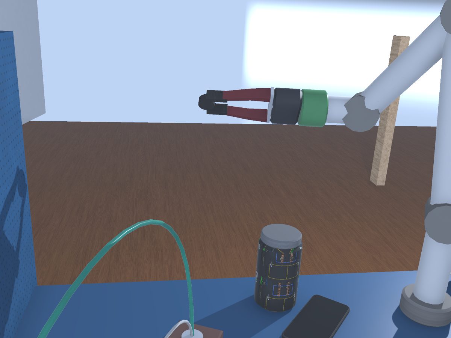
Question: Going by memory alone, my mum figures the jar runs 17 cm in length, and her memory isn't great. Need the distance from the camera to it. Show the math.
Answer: Real size ≈ 14.8 cm
Edges: (274, 312), (282, 224)
Size in pixels = √((282 - 274)² + (312 - 224)²) = 88 px
Focal length ≈ 460 px
Depth = focal length · real size / size in pixels = 460 · 14.8 / 88 = 77.4 cm
